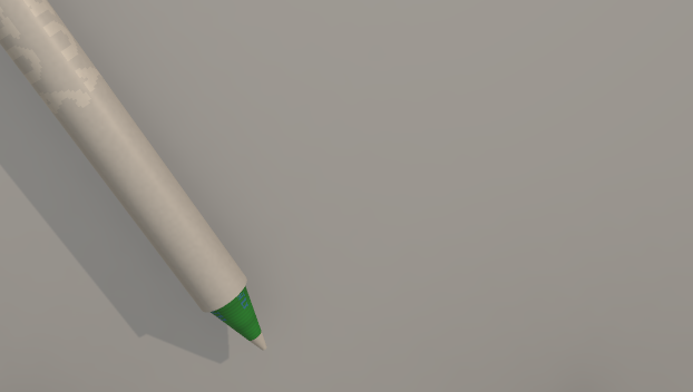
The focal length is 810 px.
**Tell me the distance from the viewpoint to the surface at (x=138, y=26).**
approximately 10.2 cm

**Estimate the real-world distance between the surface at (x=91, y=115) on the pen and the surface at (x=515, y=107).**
approximately 5.5 cm

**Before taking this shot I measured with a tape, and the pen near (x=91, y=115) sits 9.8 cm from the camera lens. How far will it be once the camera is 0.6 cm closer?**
9.2 cm

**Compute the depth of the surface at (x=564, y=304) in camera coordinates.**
approximately 12.2 cm

